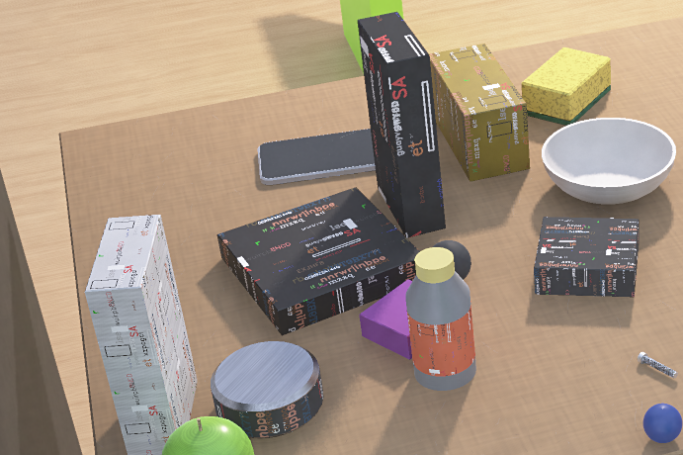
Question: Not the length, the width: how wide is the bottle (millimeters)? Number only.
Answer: 49

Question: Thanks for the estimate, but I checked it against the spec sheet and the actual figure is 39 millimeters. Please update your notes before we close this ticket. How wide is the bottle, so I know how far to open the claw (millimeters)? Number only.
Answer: 39

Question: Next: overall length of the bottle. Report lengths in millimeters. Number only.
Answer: 95

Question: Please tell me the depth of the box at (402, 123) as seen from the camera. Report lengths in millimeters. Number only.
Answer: 1030

